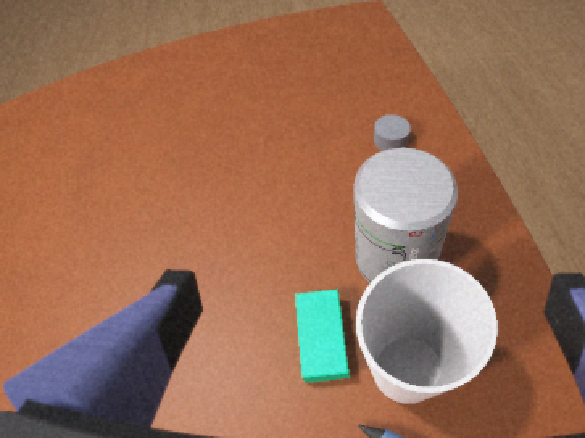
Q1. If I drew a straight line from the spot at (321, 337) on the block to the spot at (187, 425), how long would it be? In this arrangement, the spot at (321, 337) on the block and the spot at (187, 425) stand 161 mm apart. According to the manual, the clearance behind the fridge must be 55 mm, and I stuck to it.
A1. 161 mm

